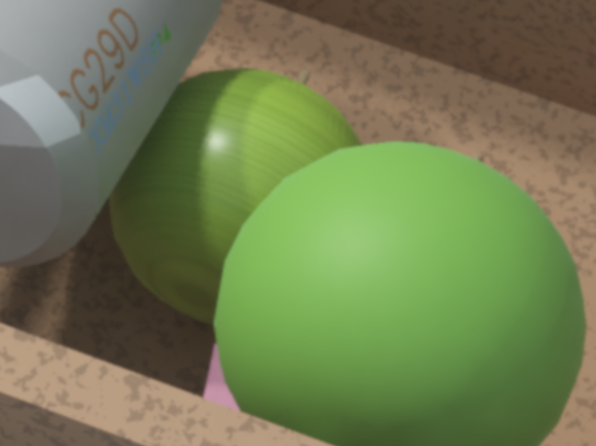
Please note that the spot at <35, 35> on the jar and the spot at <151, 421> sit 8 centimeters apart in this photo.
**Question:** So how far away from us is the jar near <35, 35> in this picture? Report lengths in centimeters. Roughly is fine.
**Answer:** It's 60 centimeters away.

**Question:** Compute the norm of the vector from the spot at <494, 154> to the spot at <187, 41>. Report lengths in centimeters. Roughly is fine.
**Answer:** Straight line: 8 centimeters.

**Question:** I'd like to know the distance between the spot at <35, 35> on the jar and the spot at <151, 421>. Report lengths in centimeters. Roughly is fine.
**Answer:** Straight line: 8 centimeters.

